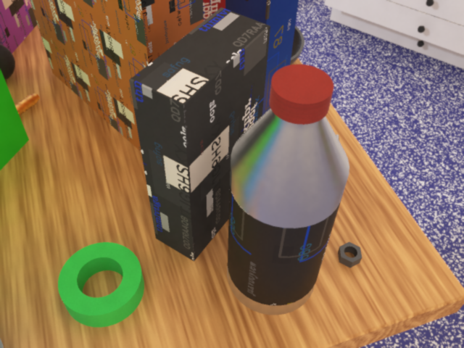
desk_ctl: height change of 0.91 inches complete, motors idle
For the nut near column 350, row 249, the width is 0.7 inches.
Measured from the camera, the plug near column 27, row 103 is 19.1 inches away.
